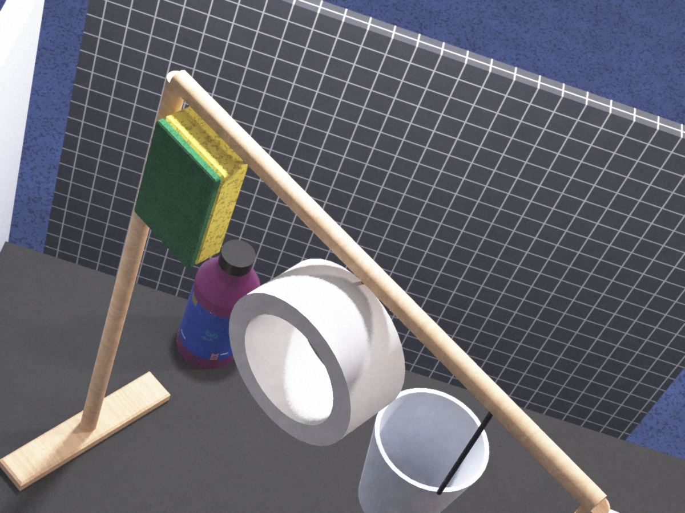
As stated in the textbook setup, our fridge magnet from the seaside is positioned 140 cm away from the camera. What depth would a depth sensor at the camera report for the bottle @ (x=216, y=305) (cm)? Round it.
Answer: 122 cm
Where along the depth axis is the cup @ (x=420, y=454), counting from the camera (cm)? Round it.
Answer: 97 cm
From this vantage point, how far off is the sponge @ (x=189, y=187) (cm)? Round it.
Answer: 89 cm
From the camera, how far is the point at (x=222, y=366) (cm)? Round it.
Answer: 130 cm
